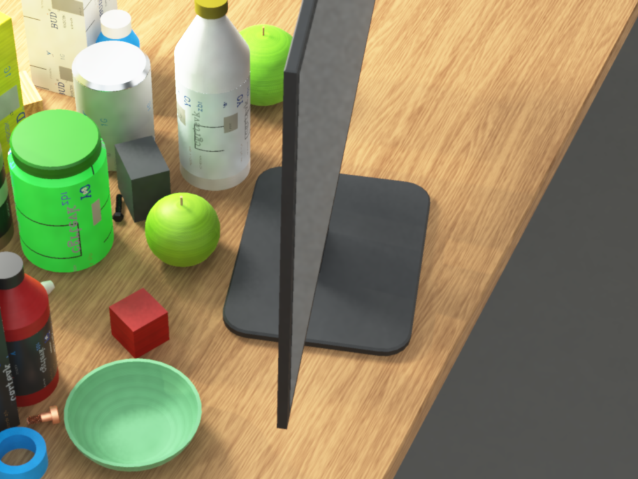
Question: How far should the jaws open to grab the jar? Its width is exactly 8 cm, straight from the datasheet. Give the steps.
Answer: Actual size = 8.0 cm (given)
Answer: 8.0 cm
